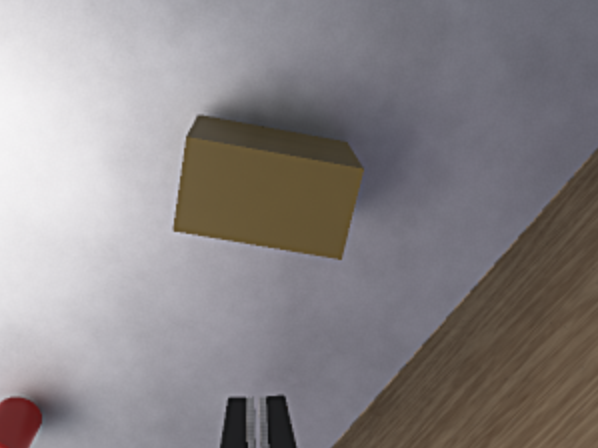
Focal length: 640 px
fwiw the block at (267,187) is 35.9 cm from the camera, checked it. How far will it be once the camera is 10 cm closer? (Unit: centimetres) 25.9
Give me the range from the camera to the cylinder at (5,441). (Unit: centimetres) 42.9
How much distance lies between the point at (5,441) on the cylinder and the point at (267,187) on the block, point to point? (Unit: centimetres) 26
